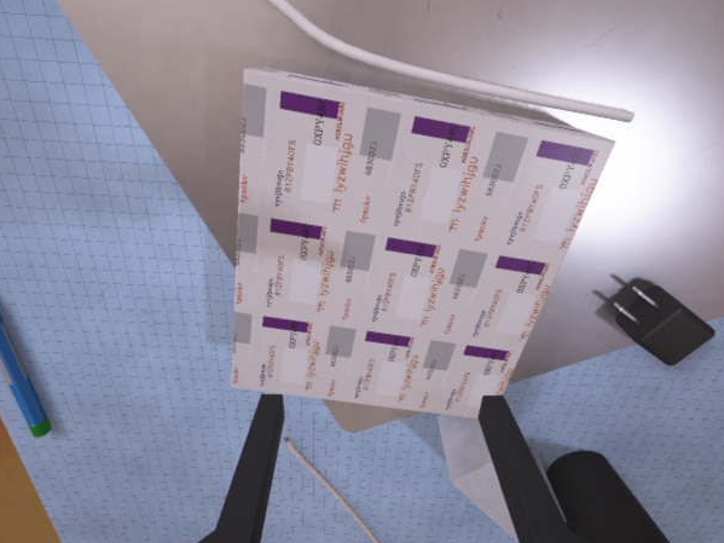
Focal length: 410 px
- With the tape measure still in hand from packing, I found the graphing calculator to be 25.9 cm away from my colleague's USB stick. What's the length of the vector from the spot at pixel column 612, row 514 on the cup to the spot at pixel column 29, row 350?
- Estimated: 37.9 cm.
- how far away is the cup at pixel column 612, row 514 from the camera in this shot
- About 25.6 cm.
